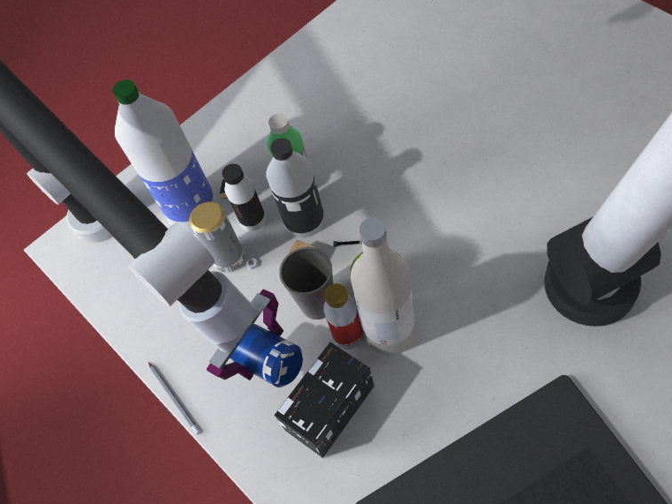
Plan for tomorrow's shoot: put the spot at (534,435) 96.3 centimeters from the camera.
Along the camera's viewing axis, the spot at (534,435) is 96.7 centimeters out.
